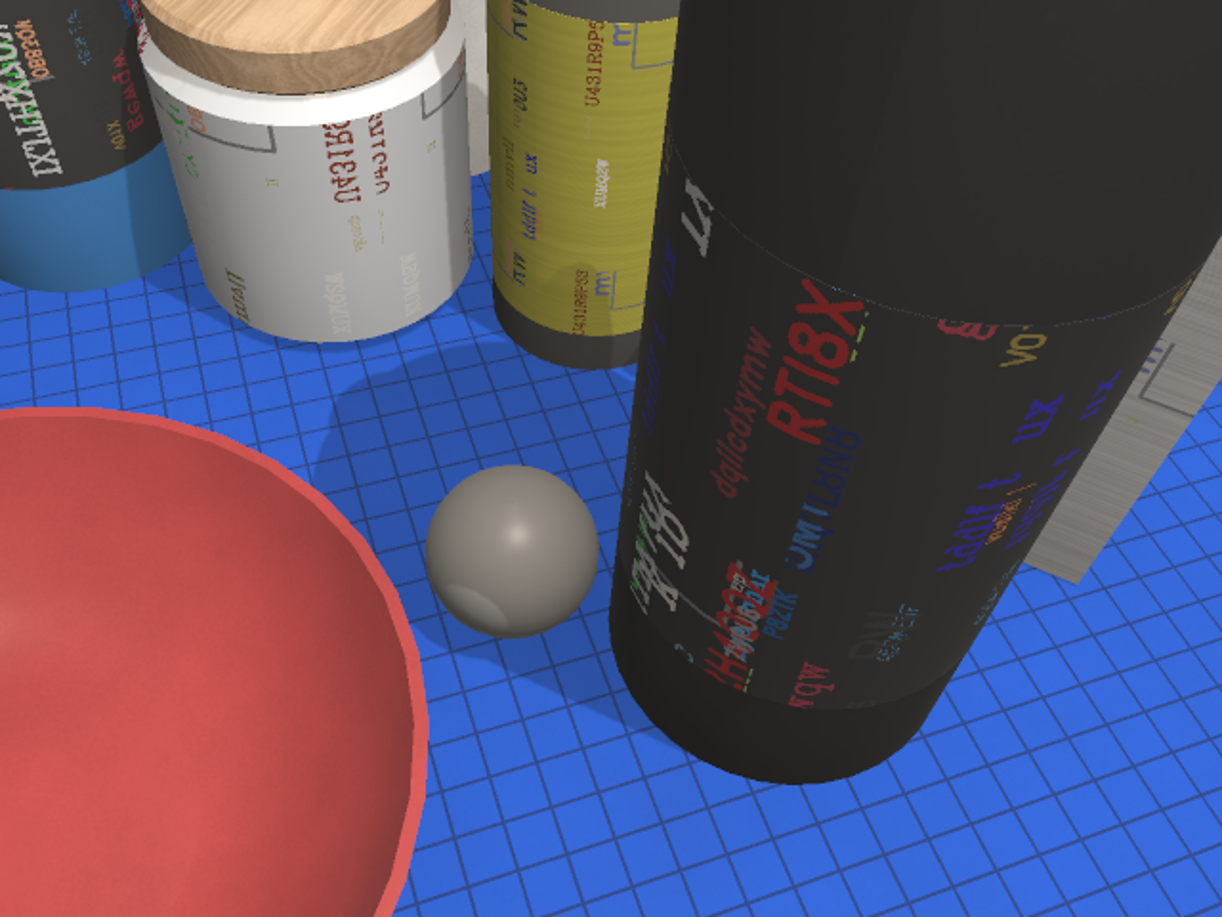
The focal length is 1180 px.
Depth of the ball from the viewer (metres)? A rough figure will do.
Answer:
0.27 meters
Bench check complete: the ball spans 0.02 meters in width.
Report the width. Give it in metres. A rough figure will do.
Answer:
0.02 meters
